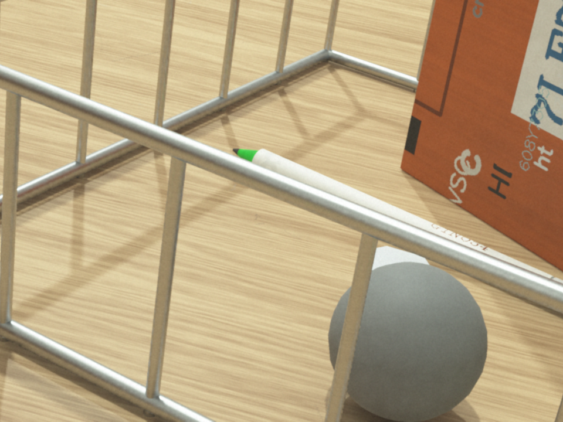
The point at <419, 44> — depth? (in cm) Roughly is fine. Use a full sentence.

The point at <419, 44> is at a depth of 61cm.

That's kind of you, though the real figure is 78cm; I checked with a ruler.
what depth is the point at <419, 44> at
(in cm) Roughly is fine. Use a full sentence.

Measured from the camera, the point at <419, 44> is 78cm away.

